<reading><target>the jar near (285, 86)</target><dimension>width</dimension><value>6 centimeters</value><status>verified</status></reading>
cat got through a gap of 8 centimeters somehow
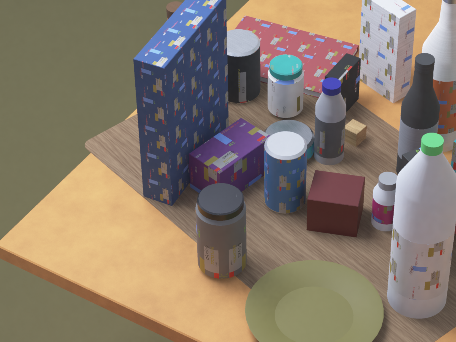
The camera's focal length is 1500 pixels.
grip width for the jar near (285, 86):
6 centimeters
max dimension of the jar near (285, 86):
11 centimeters
